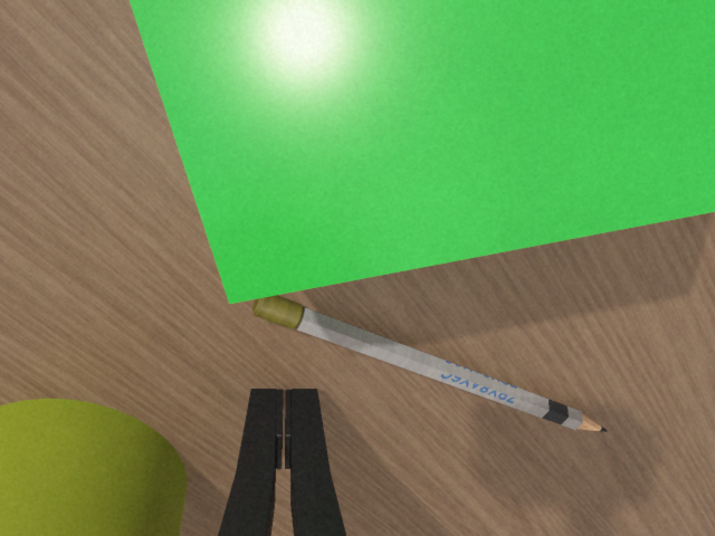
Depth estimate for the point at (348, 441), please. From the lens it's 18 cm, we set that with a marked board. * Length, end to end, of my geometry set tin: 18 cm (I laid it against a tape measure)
18 cm
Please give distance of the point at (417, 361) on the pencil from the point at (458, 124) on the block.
about 8.9 cm
